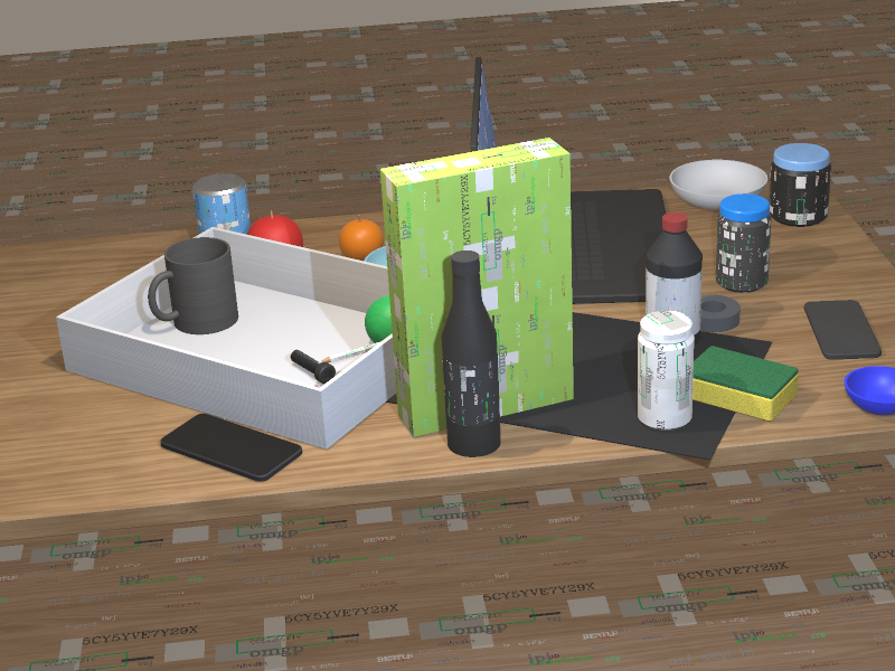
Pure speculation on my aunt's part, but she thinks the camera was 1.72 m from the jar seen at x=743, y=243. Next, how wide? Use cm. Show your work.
Depth ≈ 207.1 cm
Opposite edges: (717, 242), (769, 244)
Size in the image = √((769 − 717)² + (244 − 242)²) = 52 px
Focal length ≈ 1610 px
Physical size = depth × size in the image ÷ focal length = 207.1 × 52 ÷ 1610 = 6.7 cm
